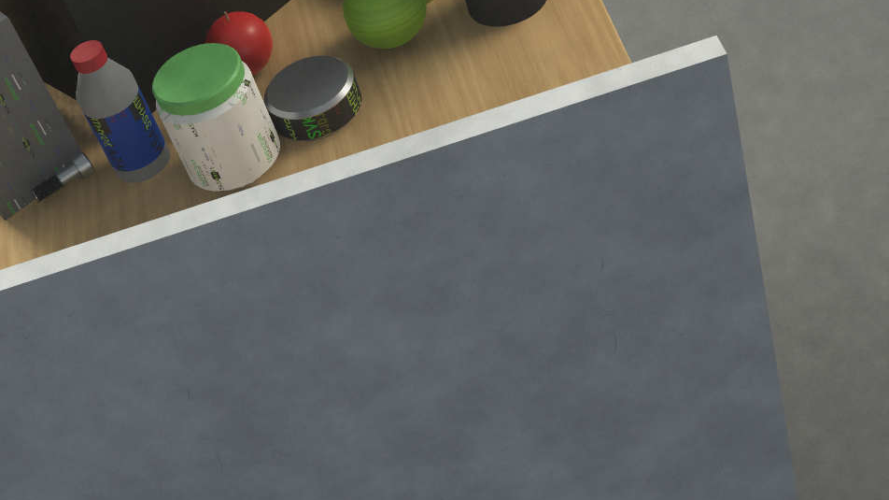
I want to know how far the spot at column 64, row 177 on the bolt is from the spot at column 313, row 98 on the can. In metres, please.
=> 0.25m.
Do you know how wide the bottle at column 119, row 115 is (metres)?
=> 0.05m.
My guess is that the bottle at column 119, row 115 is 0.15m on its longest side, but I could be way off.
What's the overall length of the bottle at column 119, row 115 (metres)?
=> 0.14m.
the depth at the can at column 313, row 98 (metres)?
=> 1.4m.
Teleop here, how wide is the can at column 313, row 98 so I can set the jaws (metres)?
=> 0.08m.
